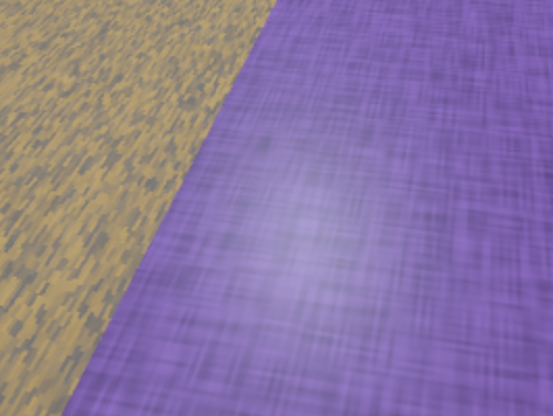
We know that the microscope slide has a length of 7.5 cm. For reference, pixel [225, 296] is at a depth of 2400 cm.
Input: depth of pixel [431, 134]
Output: 42.4 cm
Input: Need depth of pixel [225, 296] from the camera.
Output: Roughly 34.6 cm. The 2400 cm figure must have the wrong number or unit.
